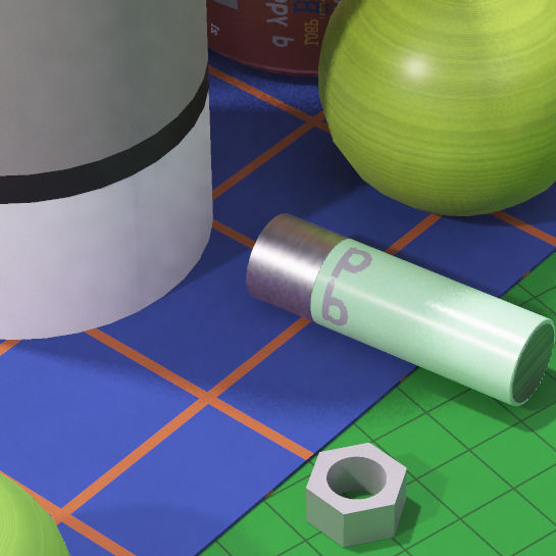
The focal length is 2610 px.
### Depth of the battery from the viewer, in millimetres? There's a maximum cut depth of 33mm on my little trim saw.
581mm

